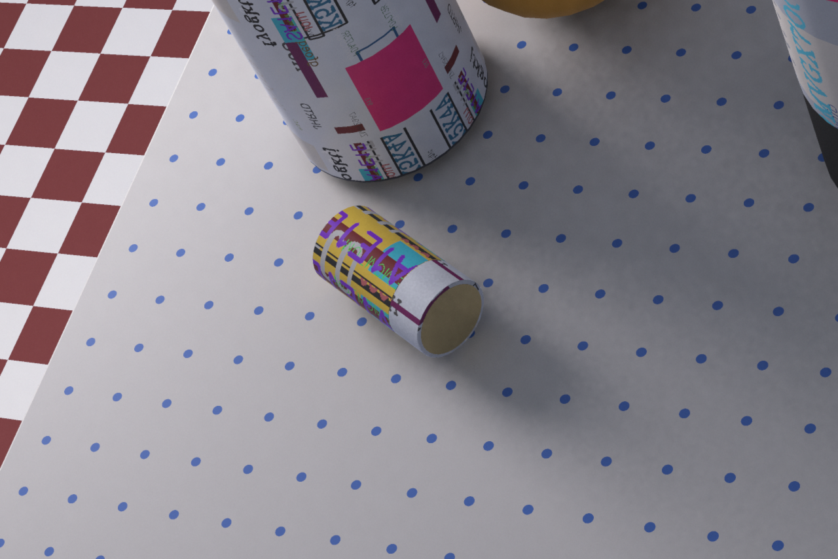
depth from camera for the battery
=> 0.689 m.
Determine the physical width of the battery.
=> 0.026 m.
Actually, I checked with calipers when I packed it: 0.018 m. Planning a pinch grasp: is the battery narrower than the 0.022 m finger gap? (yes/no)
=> Yes.
